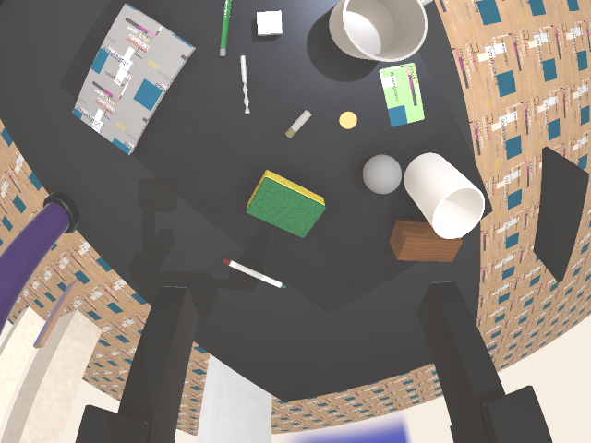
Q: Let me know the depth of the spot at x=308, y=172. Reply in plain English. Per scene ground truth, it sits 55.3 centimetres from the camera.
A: The camera is 55.3 centimetres from the spot at x=308, y=172.
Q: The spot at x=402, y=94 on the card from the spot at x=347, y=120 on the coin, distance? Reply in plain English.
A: 11.8 centimetres
